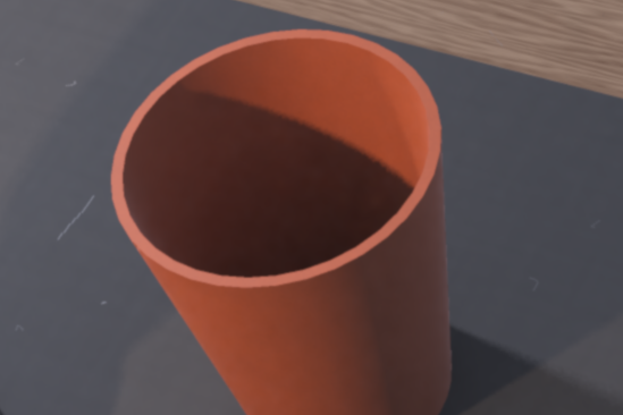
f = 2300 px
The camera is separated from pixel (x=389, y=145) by 62 cm.
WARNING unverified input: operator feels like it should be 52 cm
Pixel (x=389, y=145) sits 62 cm from the camera.
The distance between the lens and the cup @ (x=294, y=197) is 65 cm.
